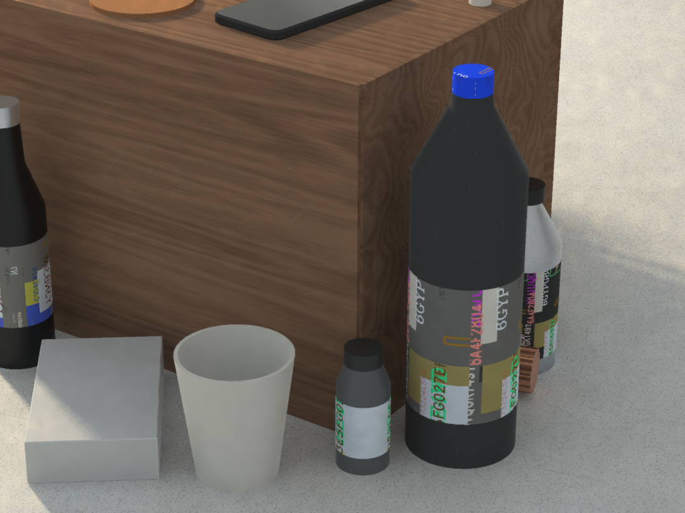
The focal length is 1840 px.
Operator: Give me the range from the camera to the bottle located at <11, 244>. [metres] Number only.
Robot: 1.5
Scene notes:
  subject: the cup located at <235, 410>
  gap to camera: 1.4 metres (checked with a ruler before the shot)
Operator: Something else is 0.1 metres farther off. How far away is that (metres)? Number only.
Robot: 1.5
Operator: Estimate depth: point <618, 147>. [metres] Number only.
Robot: 2.1
